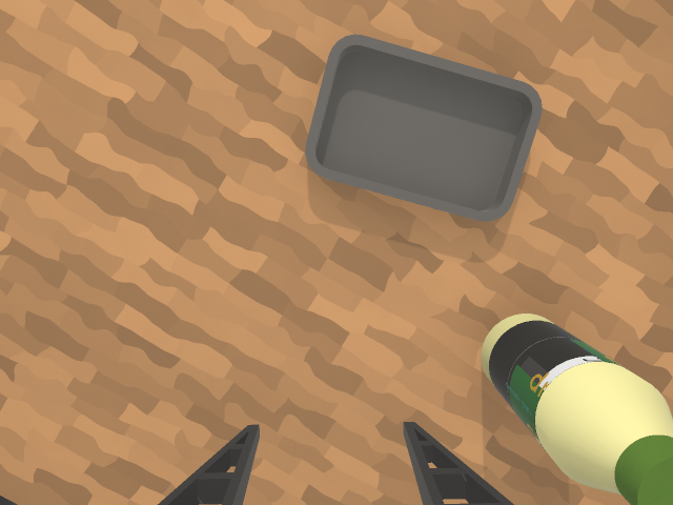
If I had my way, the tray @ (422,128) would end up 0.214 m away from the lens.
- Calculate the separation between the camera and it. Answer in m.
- around 0.263 m
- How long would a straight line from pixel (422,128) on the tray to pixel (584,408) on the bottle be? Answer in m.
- around 0.166 m
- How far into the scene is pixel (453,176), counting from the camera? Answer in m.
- around 0.267 m
